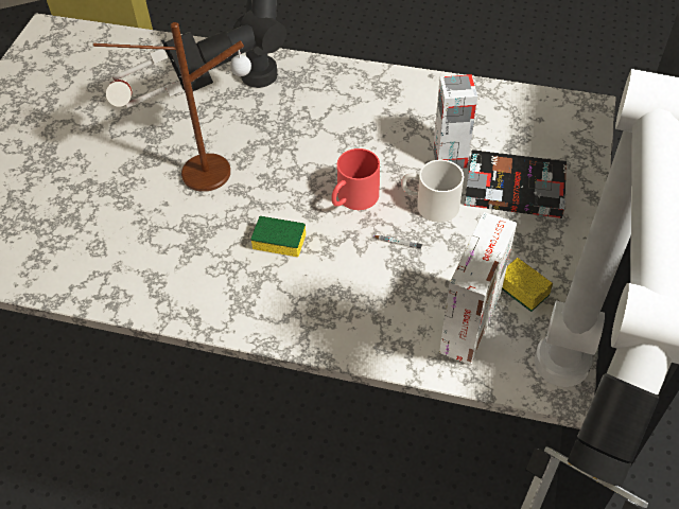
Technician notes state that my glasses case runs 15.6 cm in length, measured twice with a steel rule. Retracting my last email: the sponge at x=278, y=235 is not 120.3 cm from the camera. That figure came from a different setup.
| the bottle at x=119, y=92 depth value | 163.4 cm. |
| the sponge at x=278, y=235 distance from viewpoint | 162 cm. |
